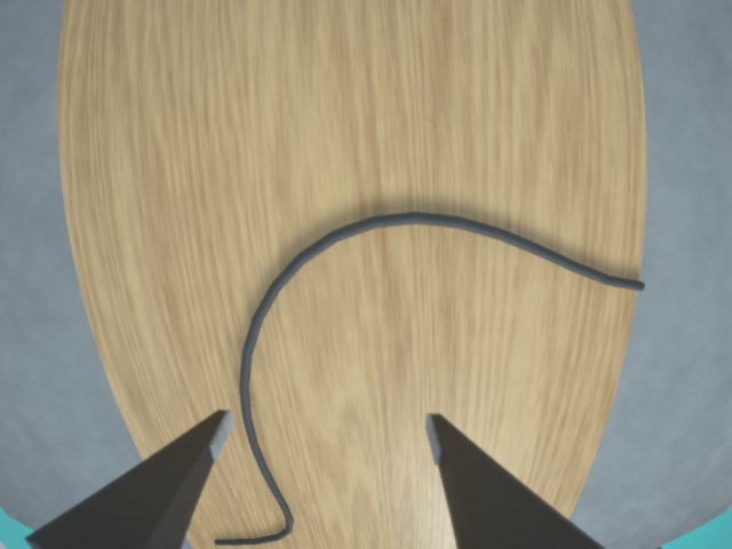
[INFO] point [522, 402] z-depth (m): 0.219
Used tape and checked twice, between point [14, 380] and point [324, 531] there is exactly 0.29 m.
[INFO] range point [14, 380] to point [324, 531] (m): 0.29
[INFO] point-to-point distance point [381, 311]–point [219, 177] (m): 0.104
